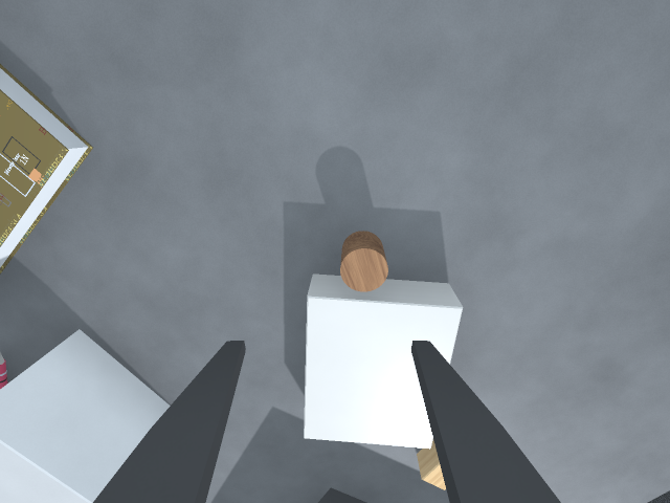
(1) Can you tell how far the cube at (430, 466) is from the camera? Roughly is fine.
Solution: 26 cm
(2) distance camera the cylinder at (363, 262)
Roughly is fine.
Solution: 19 cm
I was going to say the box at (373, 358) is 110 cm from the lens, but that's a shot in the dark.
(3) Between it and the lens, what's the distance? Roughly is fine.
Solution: 21 cm
